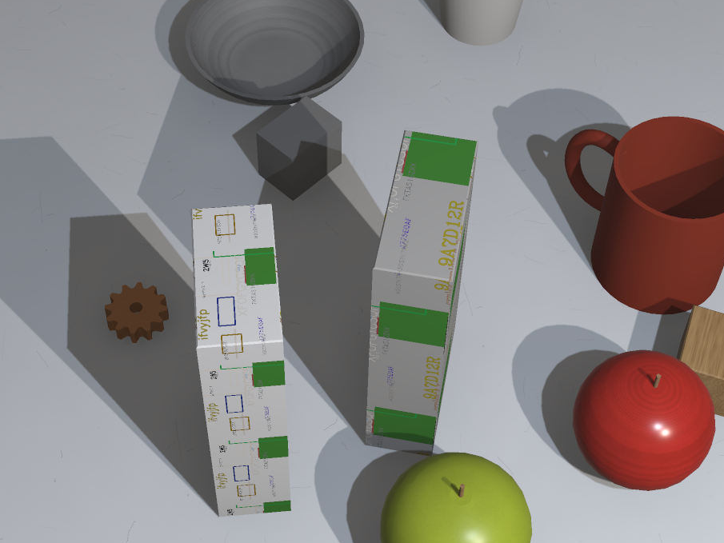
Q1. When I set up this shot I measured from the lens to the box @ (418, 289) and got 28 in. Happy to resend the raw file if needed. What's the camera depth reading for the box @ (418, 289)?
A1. 28 in.

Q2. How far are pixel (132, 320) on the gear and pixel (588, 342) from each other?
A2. 11.2 in.

